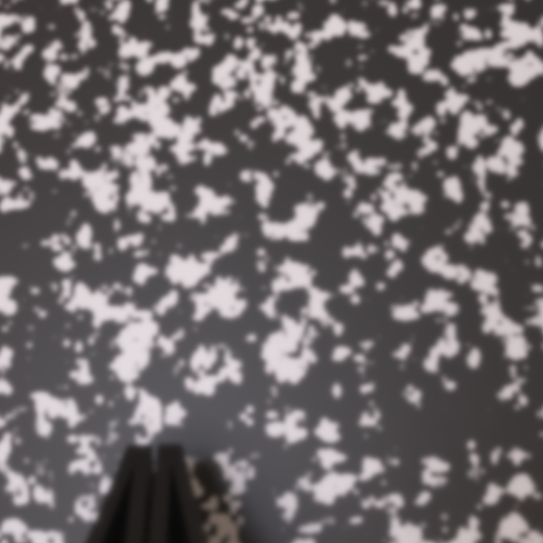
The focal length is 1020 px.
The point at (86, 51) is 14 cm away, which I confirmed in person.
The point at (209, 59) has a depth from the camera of 13.8 cm.
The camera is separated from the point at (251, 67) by 13.7 cm.
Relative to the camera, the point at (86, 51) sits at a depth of 14 cm.
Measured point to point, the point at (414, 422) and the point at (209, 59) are 5.5 cm apart.
